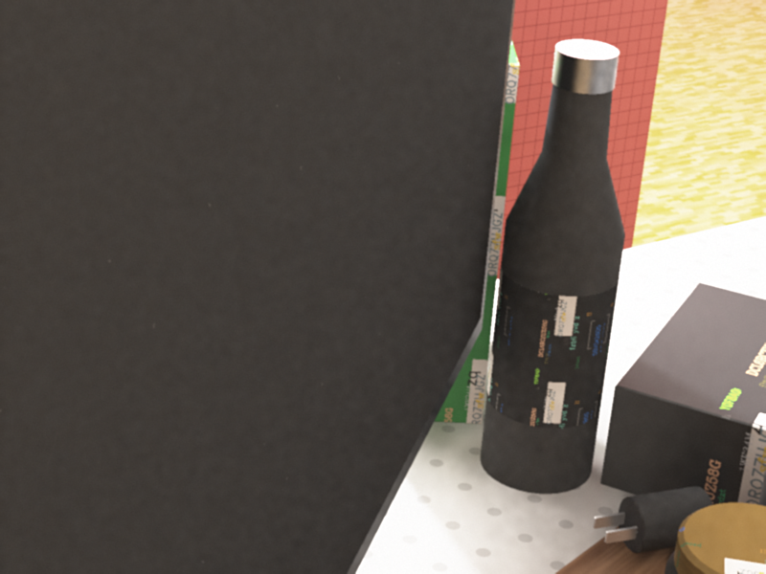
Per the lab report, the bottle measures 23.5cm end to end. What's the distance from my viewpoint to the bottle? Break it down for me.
Physical span = 23.5 cm (from the question)
Edge pixels: (535, 493), (586, 40)
Span in the image = sqrt((586 - 535)^2 + (493 - 40)^2) = 456 px
Focal length ≈ 1610 px
Distance from the camera = focal length * physical span / span in the image = 1610 * 23.5 / 456 = 83.0 cm
